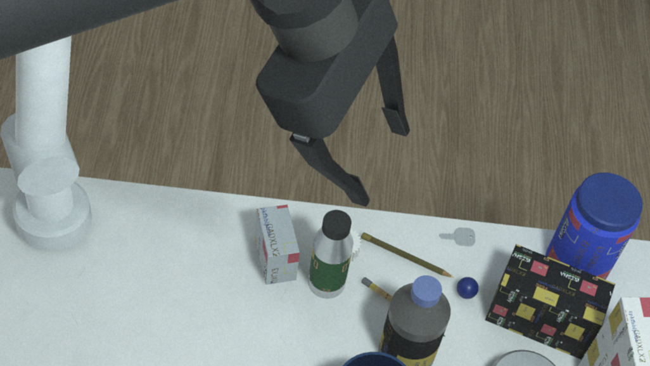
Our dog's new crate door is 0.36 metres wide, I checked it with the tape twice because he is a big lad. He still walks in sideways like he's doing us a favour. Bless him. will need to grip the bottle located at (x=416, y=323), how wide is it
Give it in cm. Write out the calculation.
Distance ≈ 111.1 cm
Edges: (387, 313), (443, 334)
Span in the image = sqrt((443 - 387)^2 + (334 - 313)^2) = 60 px
Focal length ≈ 1090 px
Actual span = distance * span in the image / focal length = 111.1 * 60 / 1090 = 6.1 cm
